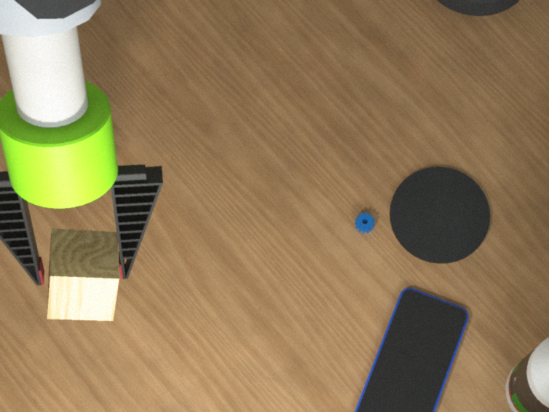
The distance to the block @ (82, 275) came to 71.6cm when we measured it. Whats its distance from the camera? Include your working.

Depth = 71.6 cm (from the question)
Answer: 71.6 cm
